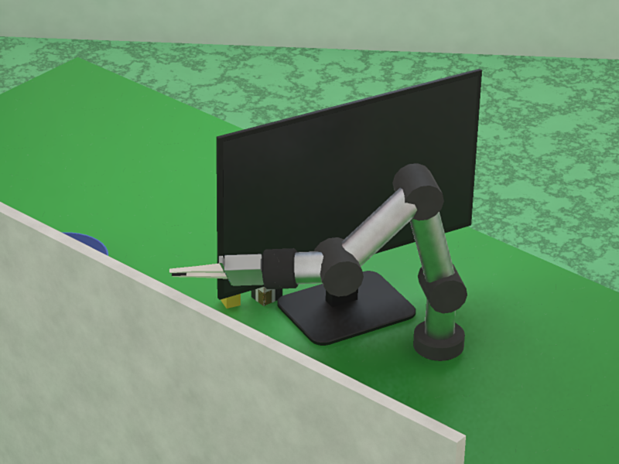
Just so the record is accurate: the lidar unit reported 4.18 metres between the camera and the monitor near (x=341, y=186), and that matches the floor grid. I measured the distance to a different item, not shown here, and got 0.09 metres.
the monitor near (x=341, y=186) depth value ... 4.18 metres
